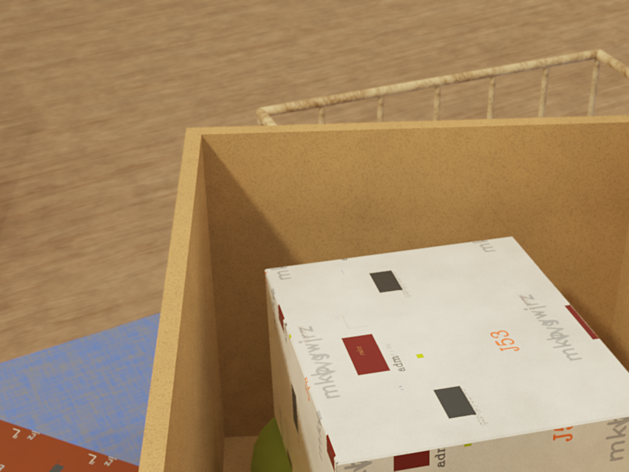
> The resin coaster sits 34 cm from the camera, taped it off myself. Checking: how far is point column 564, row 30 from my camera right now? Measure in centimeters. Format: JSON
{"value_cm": 355}
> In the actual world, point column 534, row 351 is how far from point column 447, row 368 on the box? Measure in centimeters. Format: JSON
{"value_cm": 4}
